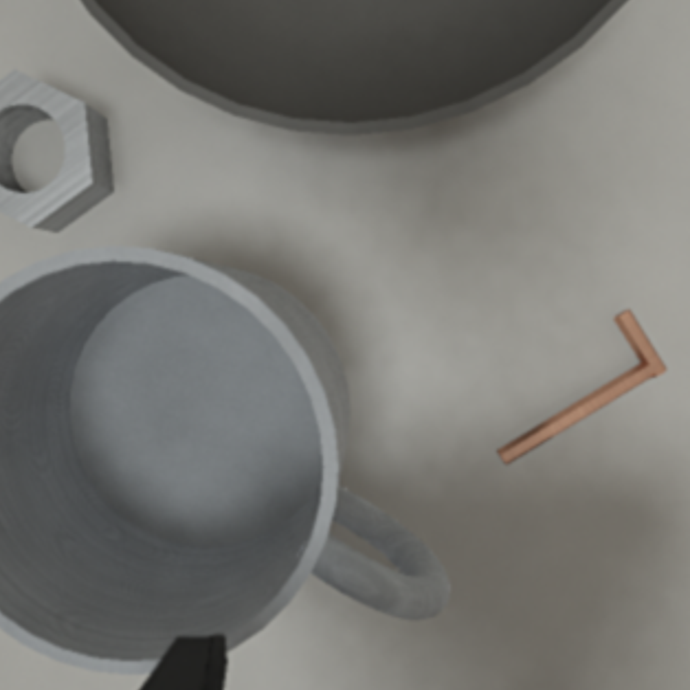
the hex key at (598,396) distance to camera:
25 centimeters
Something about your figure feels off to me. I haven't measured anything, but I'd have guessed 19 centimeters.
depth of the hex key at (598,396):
25 centimeters
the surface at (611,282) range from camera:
25 centimeters
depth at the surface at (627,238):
25 centimeters
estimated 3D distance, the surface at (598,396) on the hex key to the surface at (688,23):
11 centimeters
